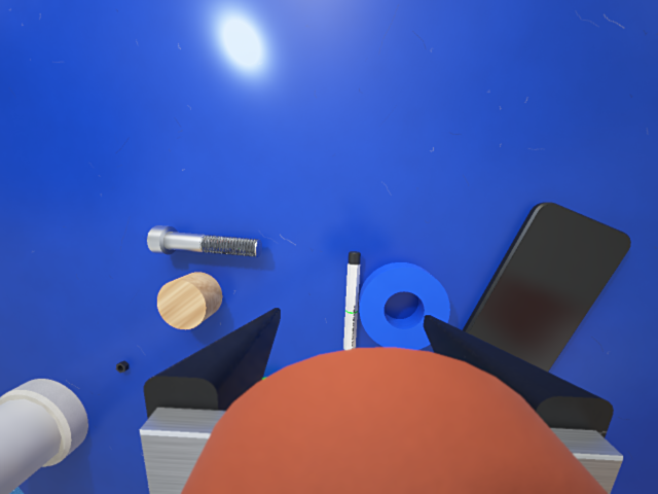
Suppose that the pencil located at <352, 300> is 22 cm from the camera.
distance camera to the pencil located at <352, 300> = 22 cm
